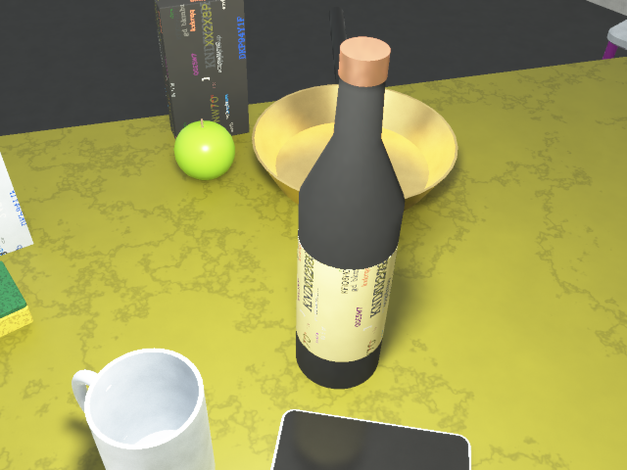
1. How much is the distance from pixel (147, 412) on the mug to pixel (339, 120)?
271 millimetres
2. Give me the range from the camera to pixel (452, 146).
767 millimetres
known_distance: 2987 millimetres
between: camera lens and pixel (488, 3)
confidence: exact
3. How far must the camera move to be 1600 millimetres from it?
1387 millimetres
